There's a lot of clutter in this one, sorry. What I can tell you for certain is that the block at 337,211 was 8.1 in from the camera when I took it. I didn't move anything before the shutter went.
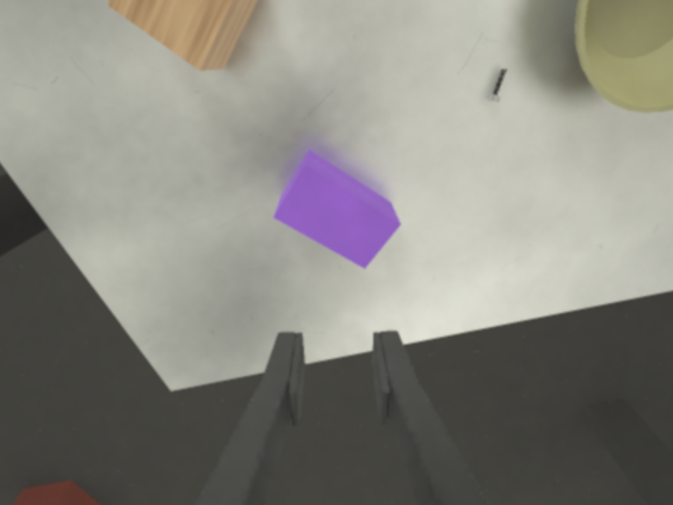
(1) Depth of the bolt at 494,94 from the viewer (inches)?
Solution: 8.1 in
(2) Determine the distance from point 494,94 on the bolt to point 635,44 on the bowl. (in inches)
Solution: 3.1 in
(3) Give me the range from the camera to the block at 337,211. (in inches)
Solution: 8.1 in
